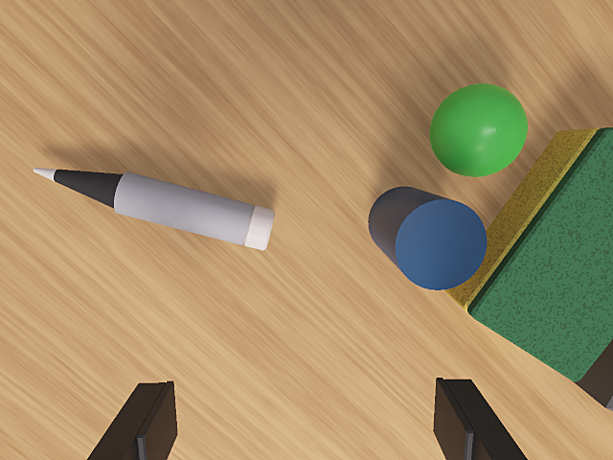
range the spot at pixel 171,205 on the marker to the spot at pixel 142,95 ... 1.9 in
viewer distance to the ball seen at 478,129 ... 6 in
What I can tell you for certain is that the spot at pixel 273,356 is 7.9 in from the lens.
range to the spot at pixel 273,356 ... 7.9 in
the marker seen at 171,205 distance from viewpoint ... 6.6 in
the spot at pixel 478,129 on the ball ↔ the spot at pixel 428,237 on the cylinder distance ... 1.7 in
